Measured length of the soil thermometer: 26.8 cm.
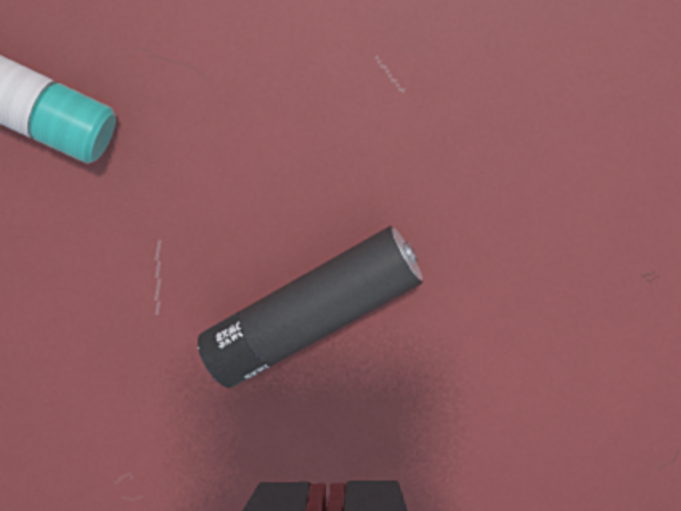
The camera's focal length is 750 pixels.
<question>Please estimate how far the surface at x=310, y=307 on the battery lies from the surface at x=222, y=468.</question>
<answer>5.7 cm</answer>
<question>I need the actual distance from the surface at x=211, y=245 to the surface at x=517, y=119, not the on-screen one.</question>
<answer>7.2 cm</answer>
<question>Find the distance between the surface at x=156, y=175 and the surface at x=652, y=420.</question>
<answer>13 cm</answer>
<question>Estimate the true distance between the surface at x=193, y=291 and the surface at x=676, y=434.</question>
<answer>12.2 cm</answer>
